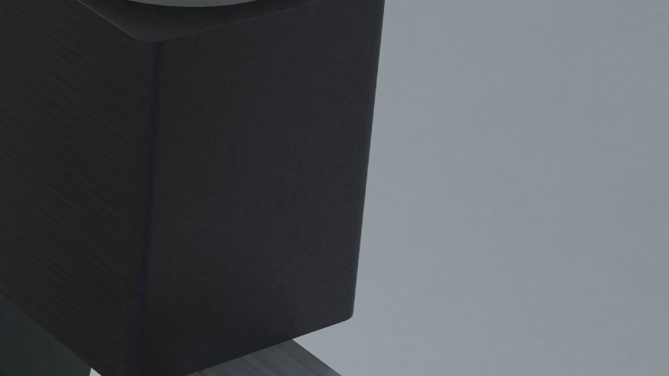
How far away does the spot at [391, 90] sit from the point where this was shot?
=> Roughly 91.2 cm.
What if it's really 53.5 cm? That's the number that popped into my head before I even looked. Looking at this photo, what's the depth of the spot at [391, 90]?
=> Roughly 91.2 cm.
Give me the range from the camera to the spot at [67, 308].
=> Roughly 39.8 cm.
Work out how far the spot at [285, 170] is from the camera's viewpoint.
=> Roughly 39.2 cm.
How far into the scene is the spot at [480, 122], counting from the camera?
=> Roughly 89.2 cm.
